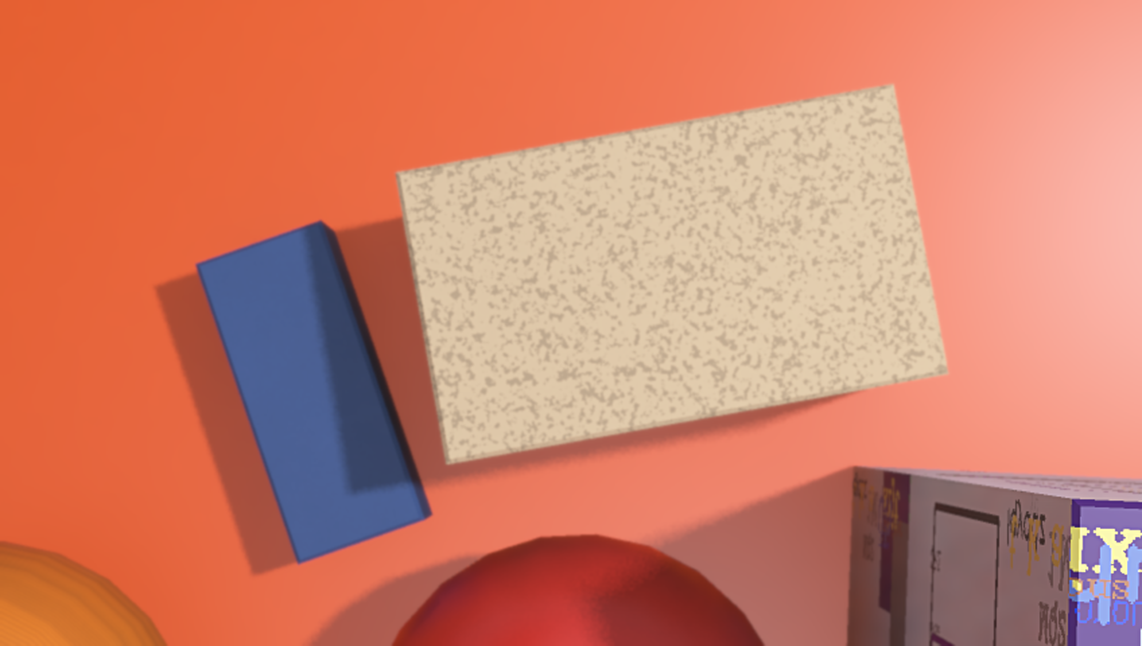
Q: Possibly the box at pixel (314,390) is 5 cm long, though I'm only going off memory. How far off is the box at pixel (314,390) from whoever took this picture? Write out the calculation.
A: Real span ~ 6.0 cm
Endpoints: (262, 241), (365, 540)
Apparent span = sqrt((365 - 262)**2 + (540 - 241)**2) = 316 px
Focal length ~ 1830 px
Distance = focal length * real span / apparent span = 1830 * 6.0 / 316 = 34.7 cm
